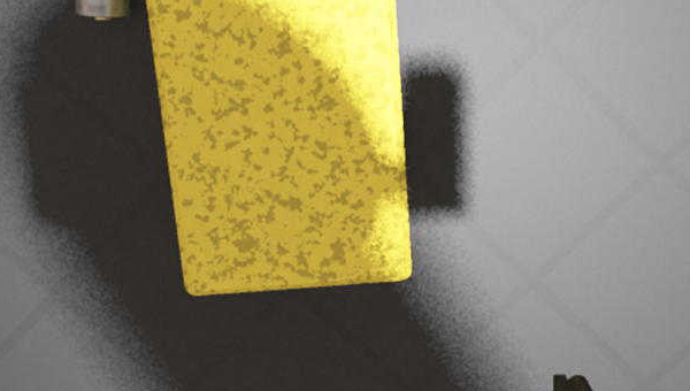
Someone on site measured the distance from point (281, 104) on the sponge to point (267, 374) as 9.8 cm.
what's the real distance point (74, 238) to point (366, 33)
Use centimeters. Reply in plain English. 11.2 cm
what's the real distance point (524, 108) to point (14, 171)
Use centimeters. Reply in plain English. I get 14.9 cm.
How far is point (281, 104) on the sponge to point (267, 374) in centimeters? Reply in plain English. 9.8 cm
